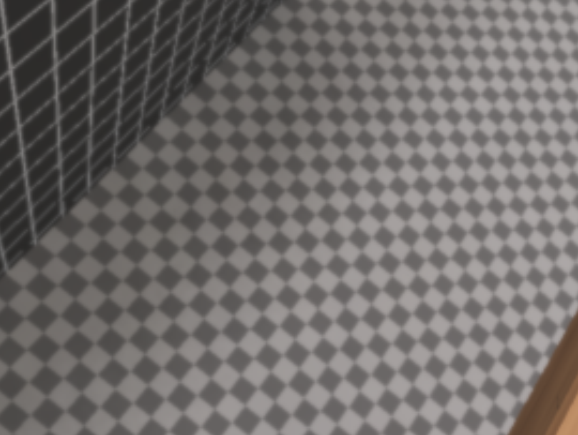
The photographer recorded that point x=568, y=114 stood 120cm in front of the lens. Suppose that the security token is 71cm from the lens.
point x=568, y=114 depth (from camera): 120cm
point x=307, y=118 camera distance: 107.8cm
